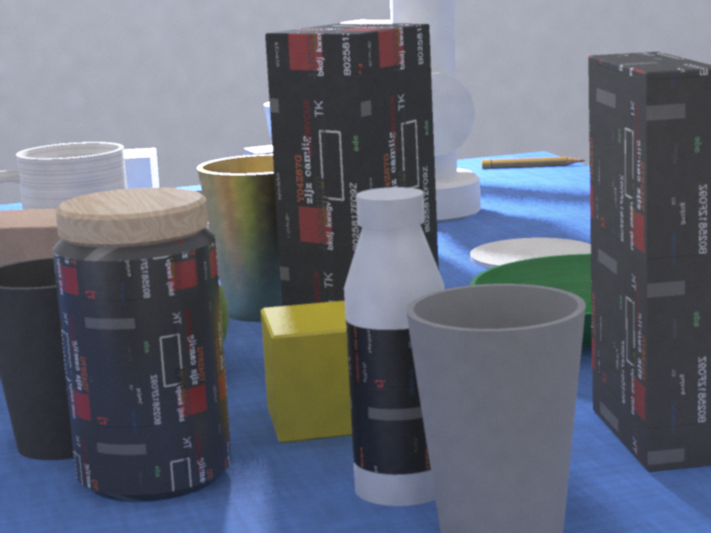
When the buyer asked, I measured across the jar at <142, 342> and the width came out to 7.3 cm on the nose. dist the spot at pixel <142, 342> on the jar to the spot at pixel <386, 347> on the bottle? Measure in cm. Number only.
11
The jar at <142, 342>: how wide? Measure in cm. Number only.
7.3
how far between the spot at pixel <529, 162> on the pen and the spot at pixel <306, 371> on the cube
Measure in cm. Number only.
81.4
